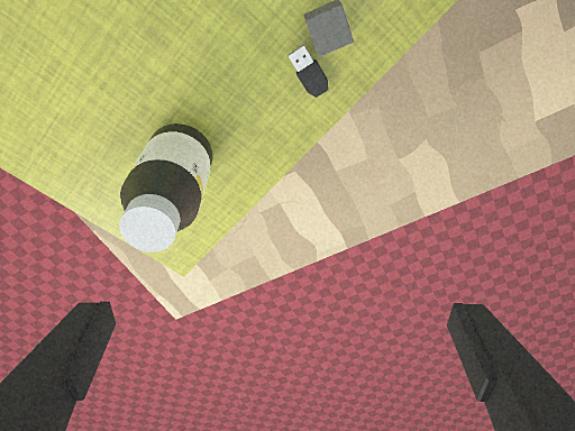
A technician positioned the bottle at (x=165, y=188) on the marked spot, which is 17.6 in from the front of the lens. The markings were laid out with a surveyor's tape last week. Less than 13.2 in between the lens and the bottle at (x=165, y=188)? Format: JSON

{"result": false}

